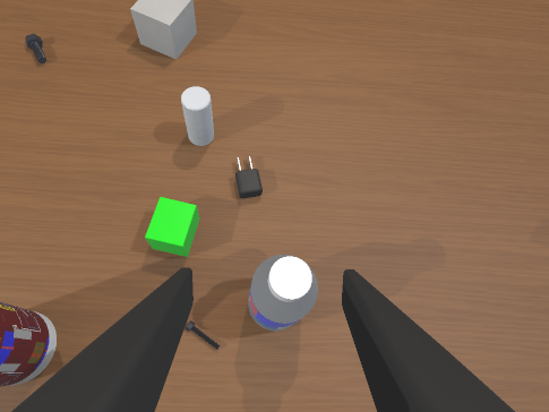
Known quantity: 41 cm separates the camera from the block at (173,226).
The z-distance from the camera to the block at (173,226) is 41 cm.
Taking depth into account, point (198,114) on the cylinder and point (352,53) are 29.1 cm apart.
